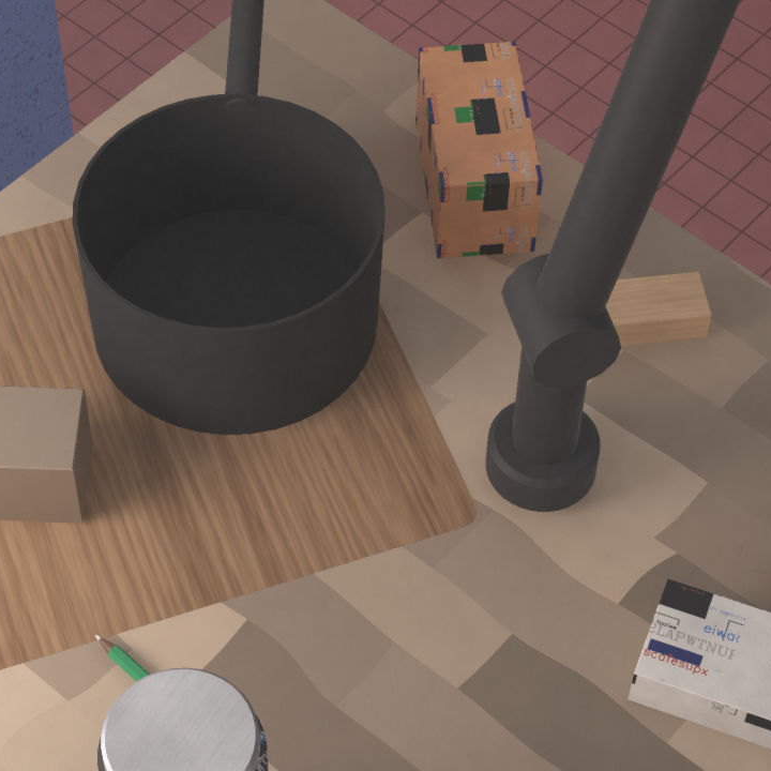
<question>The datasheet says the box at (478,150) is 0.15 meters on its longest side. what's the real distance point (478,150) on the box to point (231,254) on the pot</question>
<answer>Straight line: 0.19 meters.</answer>
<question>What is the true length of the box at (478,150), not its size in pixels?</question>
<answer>It's 0.15 meters long.</answer>
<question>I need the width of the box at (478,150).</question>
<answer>0.08 meters wide.</answer>
